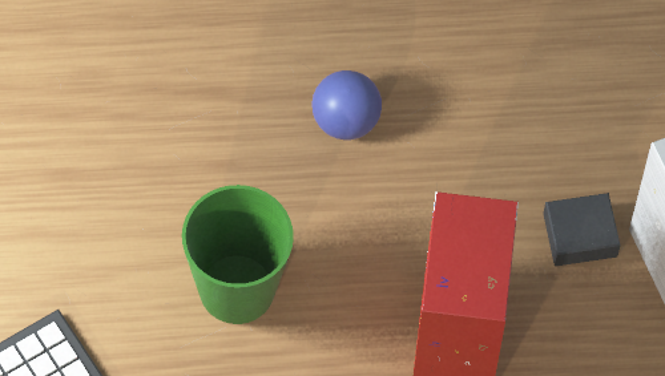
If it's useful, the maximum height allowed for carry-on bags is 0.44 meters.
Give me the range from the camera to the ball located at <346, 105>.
2.97 meters

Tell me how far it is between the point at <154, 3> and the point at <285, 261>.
0.32 meters

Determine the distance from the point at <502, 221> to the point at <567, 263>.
0.17 meters

